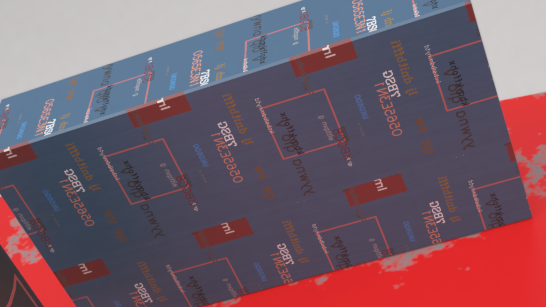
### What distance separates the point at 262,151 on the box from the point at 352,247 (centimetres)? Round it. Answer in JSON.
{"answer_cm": 5}

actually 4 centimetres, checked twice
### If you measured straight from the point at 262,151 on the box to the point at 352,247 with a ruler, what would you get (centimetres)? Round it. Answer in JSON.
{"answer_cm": 4}

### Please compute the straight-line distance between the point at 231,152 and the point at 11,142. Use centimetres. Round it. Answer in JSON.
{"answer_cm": 6}

